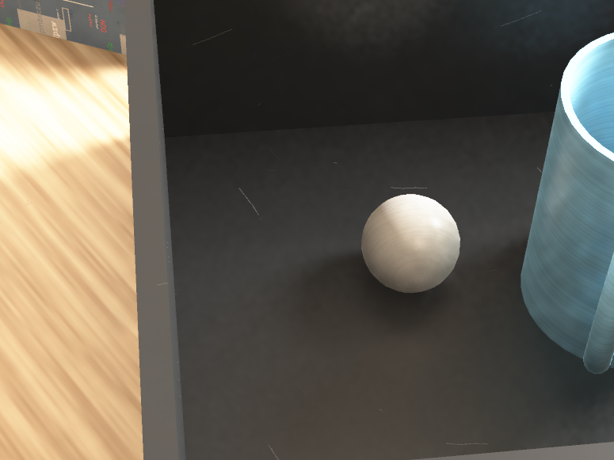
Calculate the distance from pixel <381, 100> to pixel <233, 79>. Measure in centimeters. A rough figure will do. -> 7 centimeters
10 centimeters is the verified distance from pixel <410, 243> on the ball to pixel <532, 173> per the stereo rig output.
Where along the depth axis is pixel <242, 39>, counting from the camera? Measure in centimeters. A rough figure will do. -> 58 centimeters
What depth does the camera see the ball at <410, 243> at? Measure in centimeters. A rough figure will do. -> 53 centimeters
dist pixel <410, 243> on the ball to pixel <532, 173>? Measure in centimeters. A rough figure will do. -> 10 centimeters
